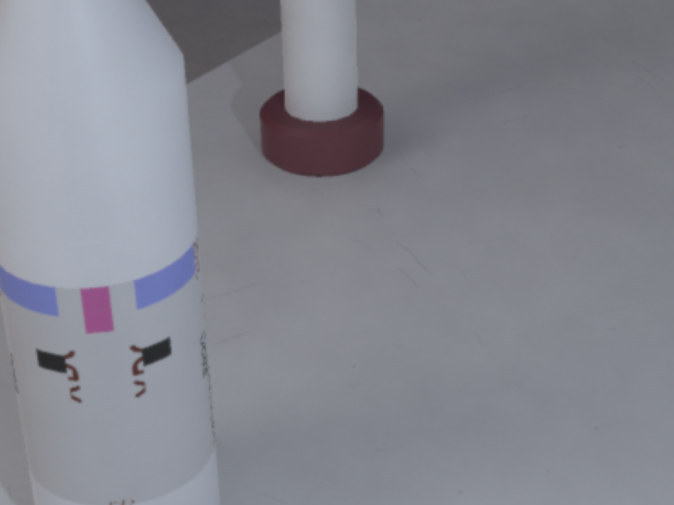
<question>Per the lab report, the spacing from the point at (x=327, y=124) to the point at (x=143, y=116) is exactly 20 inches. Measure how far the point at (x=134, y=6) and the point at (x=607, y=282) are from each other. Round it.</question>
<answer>About 19 inches.</answer>
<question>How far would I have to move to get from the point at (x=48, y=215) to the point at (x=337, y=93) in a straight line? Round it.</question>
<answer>About 20 inches.</answer>
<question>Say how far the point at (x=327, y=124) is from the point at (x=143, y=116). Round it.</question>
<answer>20 inches.</answer>
